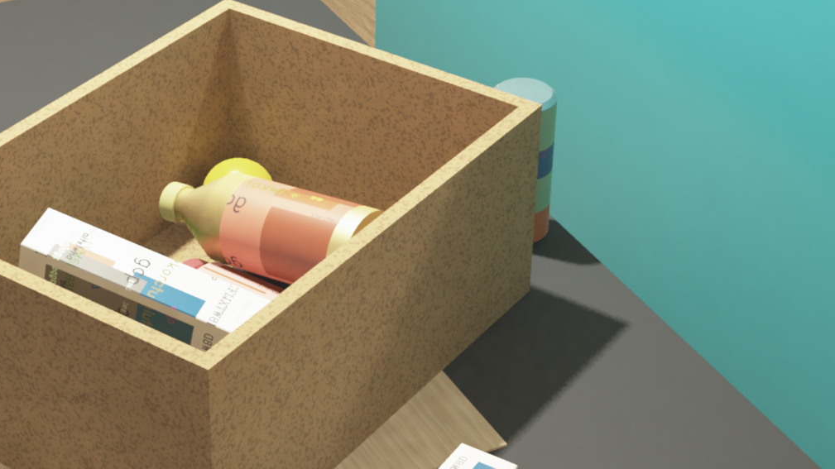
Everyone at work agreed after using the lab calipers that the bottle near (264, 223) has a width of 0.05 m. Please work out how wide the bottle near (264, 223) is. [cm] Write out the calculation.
True size ≈ 5.0 cm (given)
No estimate is needed, so the answer is 5.0 cm.
